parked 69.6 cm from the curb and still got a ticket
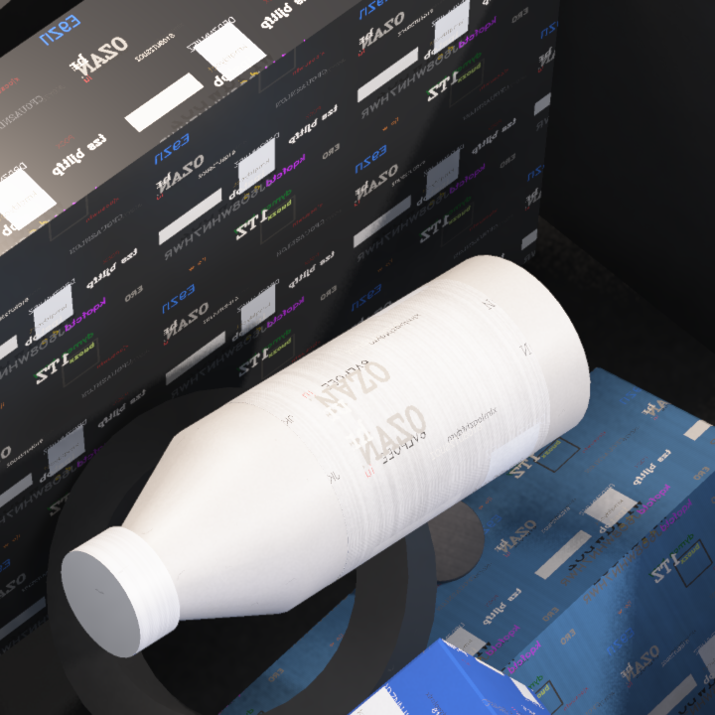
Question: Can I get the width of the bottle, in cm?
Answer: That'd be about 5.2 cm.

